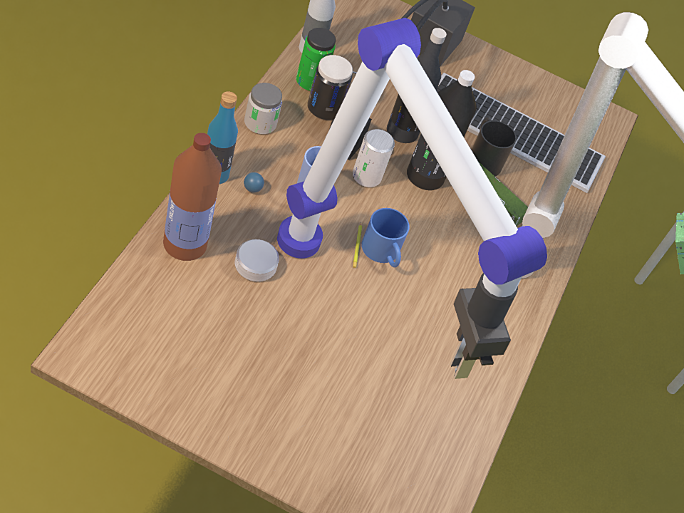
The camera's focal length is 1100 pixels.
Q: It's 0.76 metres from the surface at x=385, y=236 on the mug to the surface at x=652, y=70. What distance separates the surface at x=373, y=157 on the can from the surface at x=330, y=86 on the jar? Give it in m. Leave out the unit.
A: 0.23
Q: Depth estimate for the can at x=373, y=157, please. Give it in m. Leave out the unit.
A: 2.54
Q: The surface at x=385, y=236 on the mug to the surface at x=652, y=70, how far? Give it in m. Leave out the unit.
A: 0.76
